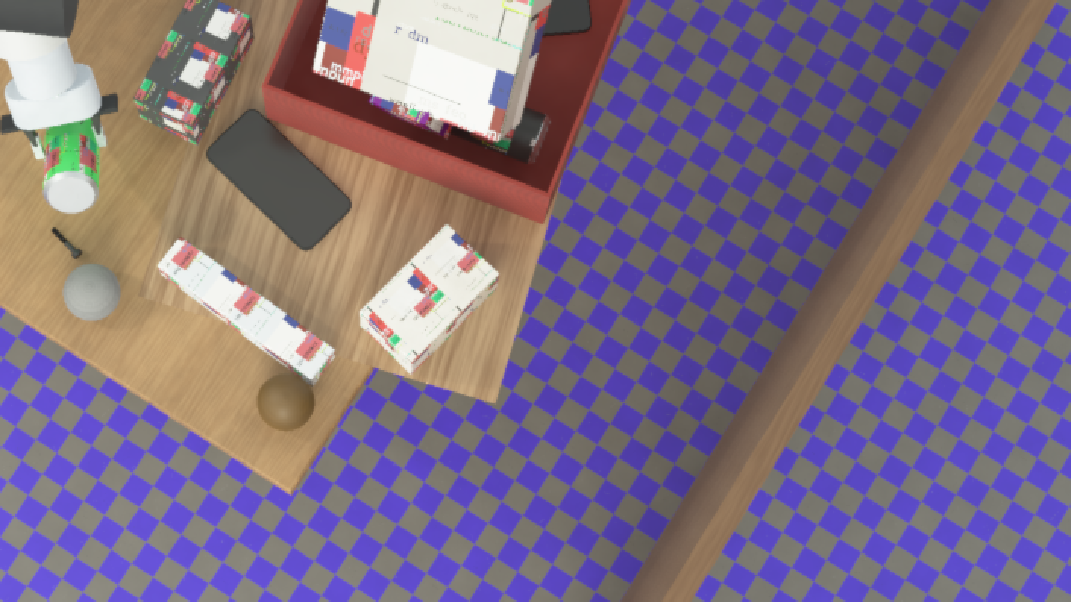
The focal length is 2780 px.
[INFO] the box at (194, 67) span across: 0.08 m
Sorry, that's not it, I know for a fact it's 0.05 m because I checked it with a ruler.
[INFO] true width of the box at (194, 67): 0.05 m
